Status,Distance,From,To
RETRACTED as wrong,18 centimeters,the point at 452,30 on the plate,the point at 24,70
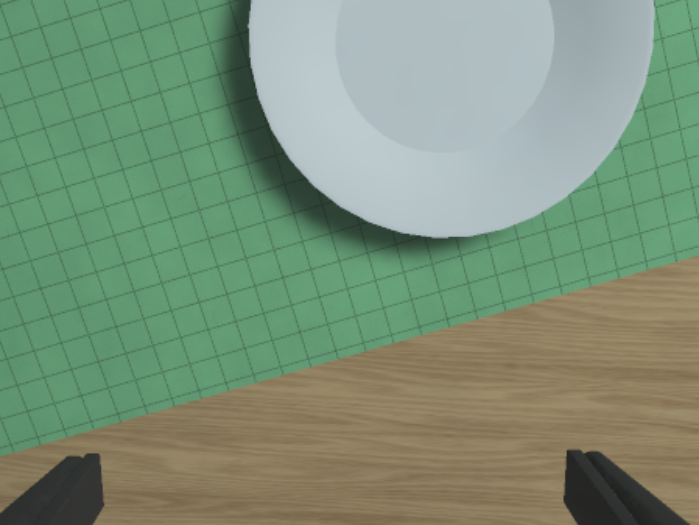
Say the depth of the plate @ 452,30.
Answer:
Roughly 34.7 centimeters.
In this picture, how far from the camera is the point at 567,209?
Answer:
Roughly 37 centimeters.
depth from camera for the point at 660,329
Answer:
Roughly 38.4 centimeters.
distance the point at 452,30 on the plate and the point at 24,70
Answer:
Roughly 22.1 centimeters.
